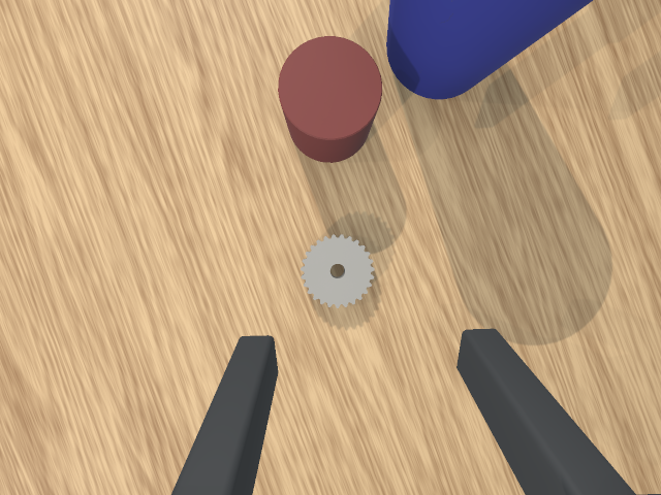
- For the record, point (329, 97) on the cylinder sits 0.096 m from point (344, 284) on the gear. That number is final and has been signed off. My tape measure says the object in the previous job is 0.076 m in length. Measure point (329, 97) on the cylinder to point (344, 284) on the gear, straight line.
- 0.096 m.
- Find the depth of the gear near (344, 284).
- Around 0.166 m.
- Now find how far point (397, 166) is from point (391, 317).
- Around 0.091 m.
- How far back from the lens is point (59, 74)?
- Around 0.174 m.
